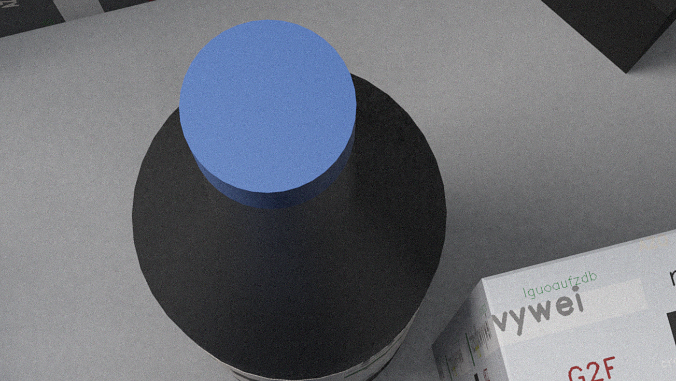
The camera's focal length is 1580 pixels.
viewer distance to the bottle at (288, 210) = 11 inches
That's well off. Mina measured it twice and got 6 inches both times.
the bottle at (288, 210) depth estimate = 6 inches
